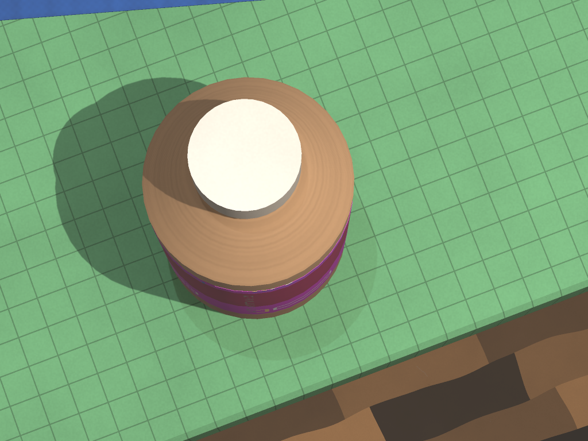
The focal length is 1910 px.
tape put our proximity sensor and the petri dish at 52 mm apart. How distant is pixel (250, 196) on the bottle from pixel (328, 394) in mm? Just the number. 810
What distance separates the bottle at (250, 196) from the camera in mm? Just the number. 500
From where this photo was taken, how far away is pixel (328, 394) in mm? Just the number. 1300
